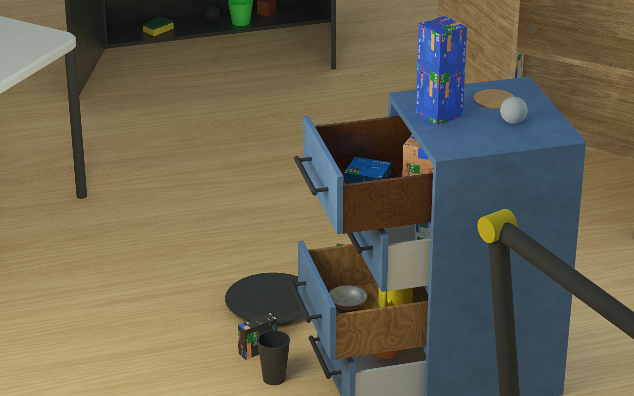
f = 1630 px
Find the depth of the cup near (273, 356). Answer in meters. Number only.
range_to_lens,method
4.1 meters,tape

4.1

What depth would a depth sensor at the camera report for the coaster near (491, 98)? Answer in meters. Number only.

3.96

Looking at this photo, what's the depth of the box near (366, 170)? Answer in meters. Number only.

3.94

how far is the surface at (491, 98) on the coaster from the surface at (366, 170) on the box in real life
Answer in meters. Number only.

0.35

